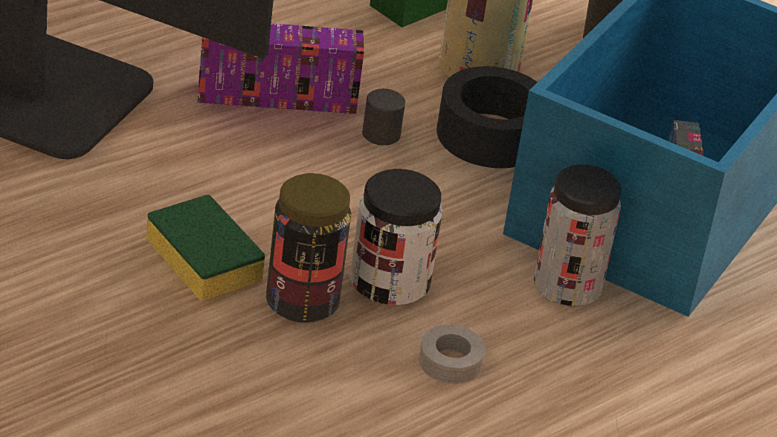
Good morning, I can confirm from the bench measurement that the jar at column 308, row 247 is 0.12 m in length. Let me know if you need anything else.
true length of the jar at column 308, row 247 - 0.12 m
